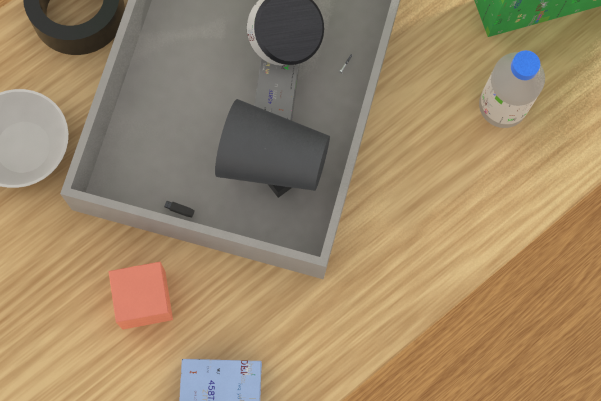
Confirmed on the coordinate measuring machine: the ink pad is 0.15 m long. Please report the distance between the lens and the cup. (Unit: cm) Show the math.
Real size: about 11.5 cm
Edges: (220, 136), (324, 162)
Size in the image = sqrt((324 - 220)^2 + (162 - 136)^2) = 107 px
Focal length: about 1160 px
Distance = focal length * real size / size in the image = 1160 * 11.5 / 107 = 124.7 cm
